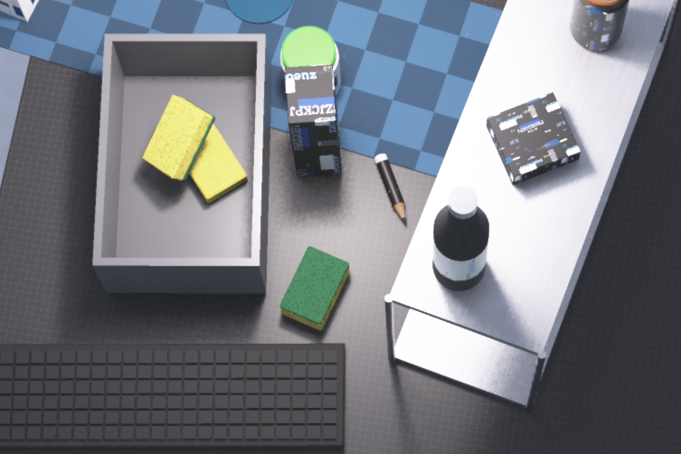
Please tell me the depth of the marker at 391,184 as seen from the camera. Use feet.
Approximately 8.7 feet
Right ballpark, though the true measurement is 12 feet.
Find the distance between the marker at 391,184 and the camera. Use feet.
12 feet
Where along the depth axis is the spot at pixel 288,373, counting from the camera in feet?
Approximately 11.7 feet
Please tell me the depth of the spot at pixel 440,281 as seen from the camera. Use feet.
Approximately 10.6 feet
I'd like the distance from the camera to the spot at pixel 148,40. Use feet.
Approximately 11.8 feet
